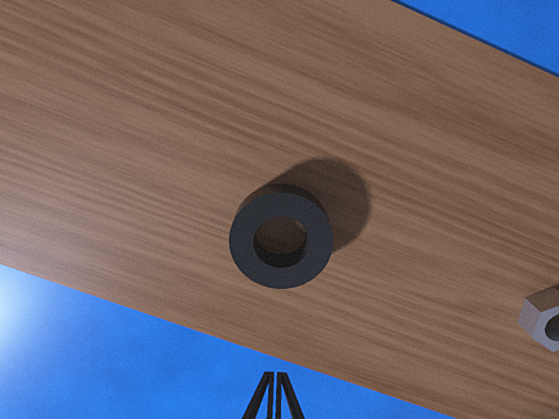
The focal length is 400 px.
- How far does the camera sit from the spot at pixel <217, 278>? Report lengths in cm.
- That's 25.9 cm.
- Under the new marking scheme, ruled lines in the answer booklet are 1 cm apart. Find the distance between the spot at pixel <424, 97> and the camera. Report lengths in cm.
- Roughly 22.2 cm from the viewpoint.
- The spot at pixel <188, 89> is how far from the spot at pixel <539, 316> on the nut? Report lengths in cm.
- approx 24.8 cm
